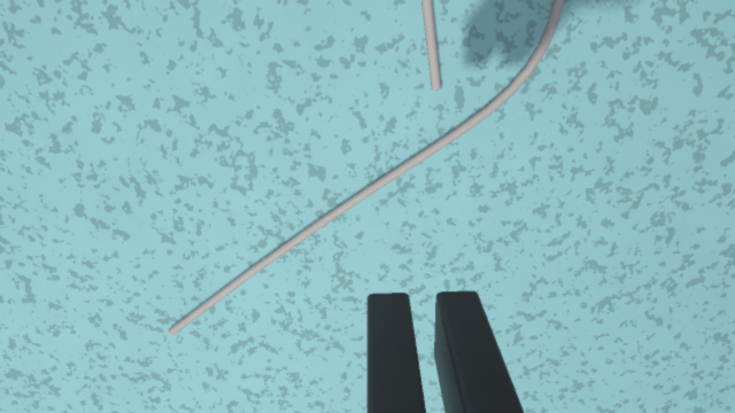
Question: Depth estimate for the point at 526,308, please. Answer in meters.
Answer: approximately 0.263 metres

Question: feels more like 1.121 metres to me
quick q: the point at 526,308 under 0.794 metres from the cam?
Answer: yep

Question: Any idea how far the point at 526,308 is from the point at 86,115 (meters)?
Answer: approximately 0.244 metres

